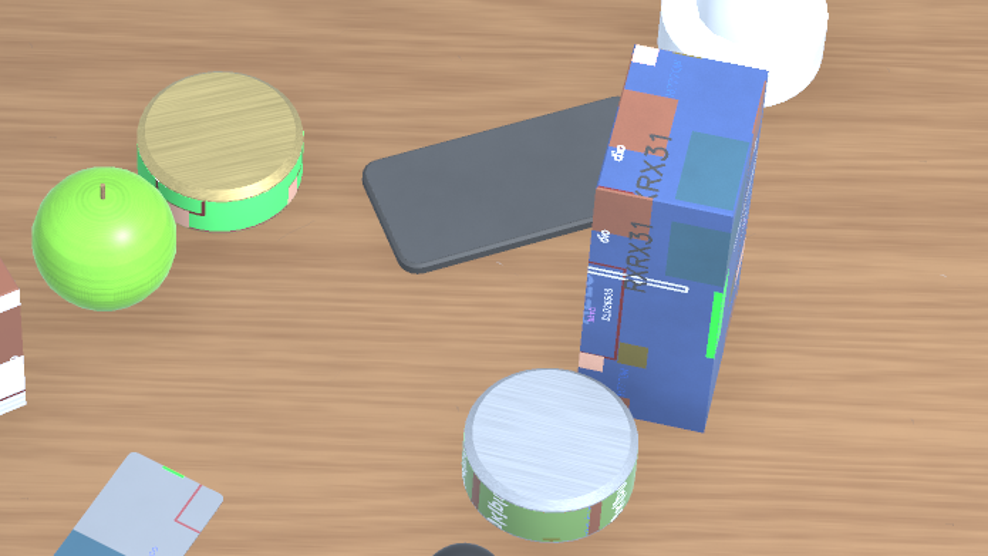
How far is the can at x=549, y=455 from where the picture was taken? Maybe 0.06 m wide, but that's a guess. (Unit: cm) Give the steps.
True size ≈ 8.5 cm
Opposite edges: (462, 455), (637, 455)
Size in pixels = 637 - 462 = 175 px
Focal length ≈ 4680 px
Depth = focal length * true size / size in pixels = 4680 * 8.5 / 175 = 227.3 cm
